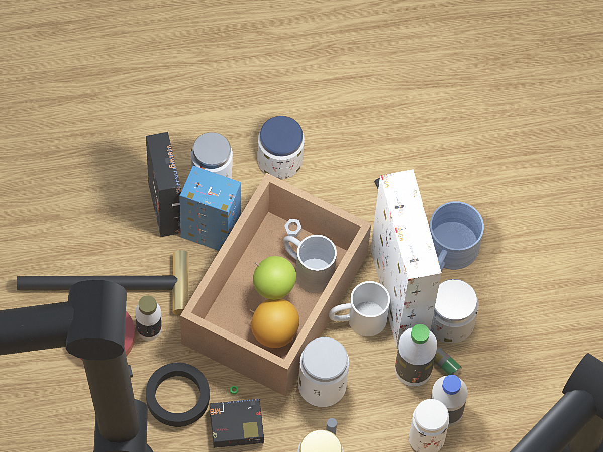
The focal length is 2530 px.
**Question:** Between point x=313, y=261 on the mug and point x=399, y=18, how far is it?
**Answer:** Just about 0.51 m.

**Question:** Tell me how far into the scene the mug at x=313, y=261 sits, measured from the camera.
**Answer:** The camera is 4.34 m from the mug at x=313, y=261.

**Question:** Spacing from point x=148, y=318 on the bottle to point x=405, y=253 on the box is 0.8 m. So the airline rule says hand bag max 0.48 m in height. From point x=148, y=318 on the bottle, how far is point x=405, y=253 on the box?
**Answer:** I get 0.8 m.

